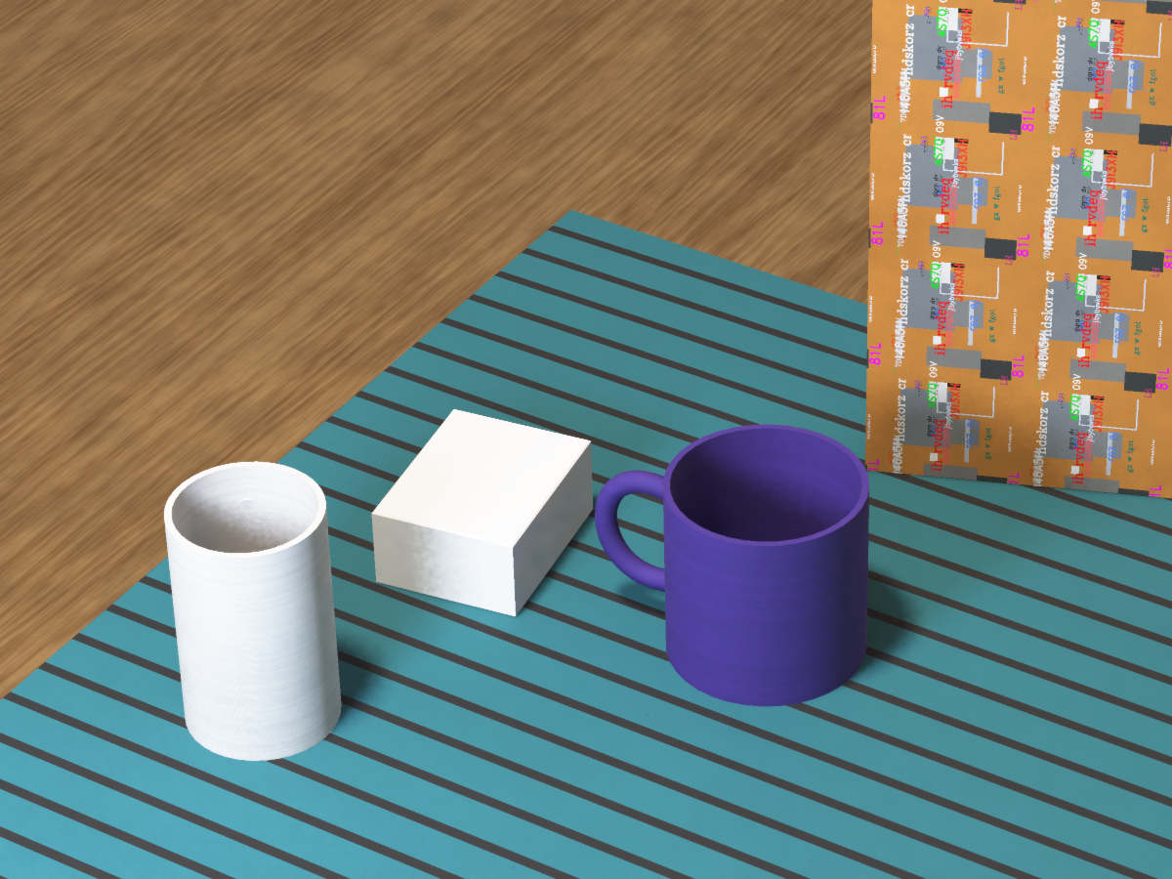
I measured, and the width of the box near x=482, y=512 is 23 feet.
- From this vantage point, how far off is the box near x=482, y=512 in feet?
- Roughly 6.2 feet.
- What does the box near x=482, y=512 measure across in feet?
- About 0.3 feet, going by the photo. Is 23 feet a typo?
